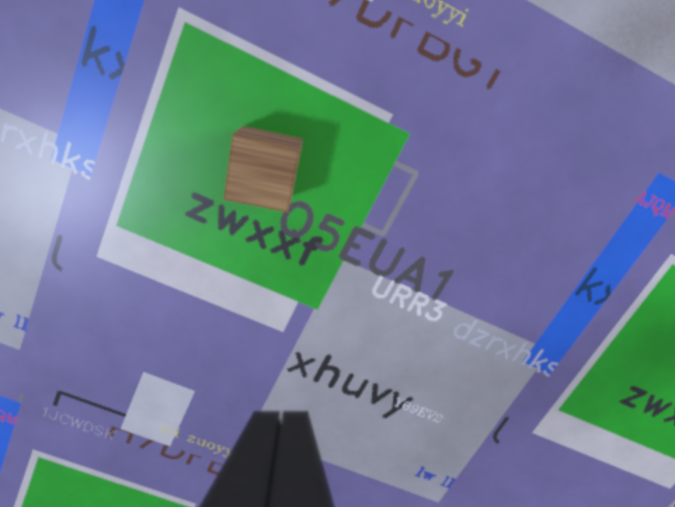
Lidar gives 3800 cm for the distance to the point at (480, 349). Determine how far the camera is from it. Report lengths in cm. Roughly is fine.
It looks closer to 41 cm, so I'd double-check that 3800 cm.

